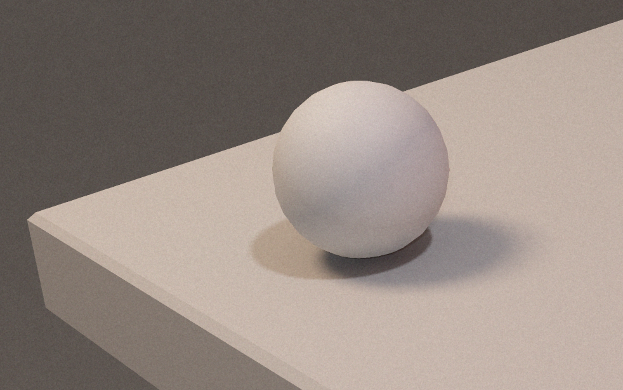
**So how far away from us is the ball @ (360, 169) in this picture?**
About 30.9cm from the camera.

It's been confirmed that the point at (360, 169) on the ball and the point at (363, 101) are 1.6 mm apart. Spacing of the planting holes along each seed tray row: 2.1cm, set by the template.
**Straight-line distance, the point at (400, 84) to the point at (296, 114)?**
approx 292.4cm

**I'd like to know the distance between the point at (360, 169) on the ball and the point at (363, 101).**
Roughly 1.6cm. The 1.6 mm figure must have the wrong number or unit.

